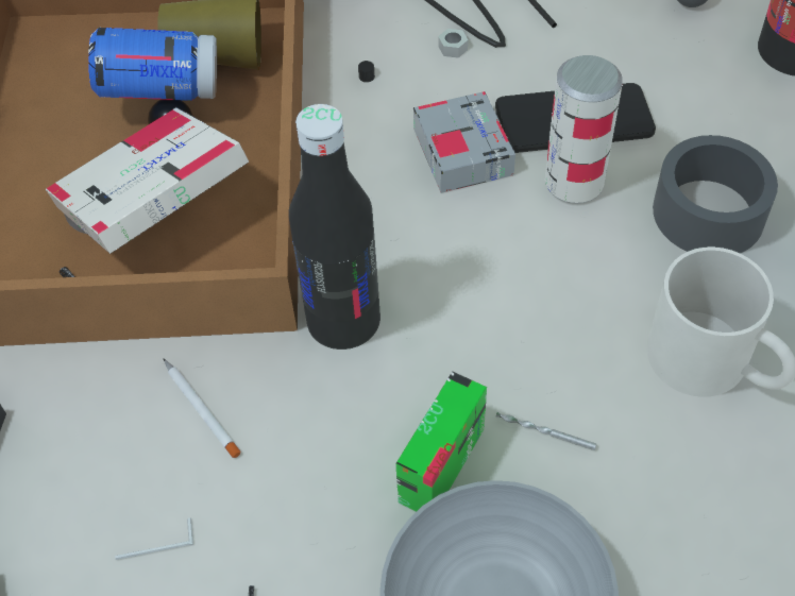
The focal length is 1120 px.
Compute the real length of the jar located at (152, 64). About 106 mm, I think.
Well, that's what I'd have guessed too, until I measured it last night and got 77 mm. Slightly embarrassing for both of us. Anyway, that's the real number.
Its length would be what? 77 mm.
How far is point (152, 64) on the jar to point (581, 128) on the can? It comes to 271 mm.
